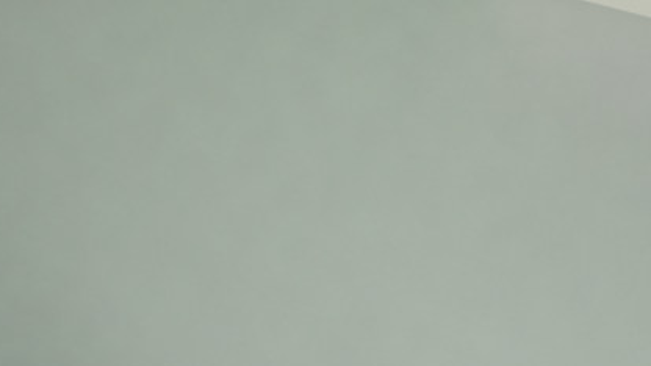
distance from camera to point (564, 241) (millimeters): 220
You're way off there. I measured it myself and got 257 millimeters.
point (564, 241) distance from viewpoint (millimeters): 257
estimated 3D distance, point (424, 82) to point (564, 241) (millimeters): 87
